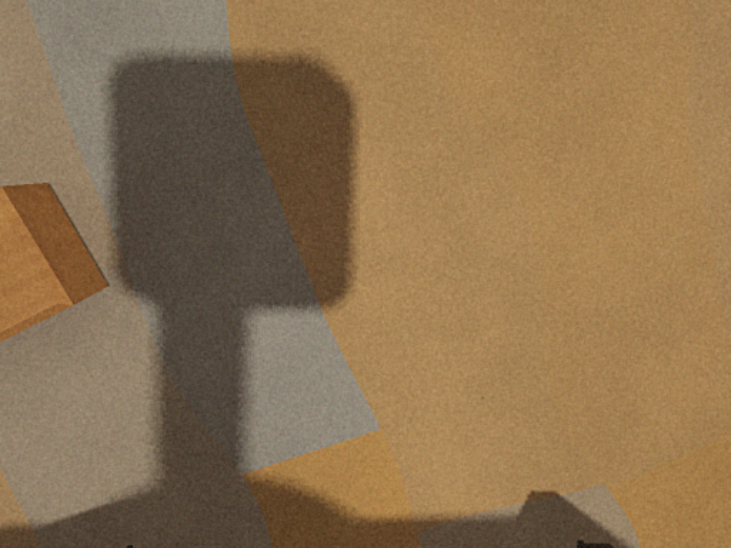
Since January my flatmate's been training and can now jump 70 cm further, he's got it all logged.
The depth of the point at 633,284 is 12.6 cm.
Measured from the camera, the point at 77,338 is 12.4 cm away.
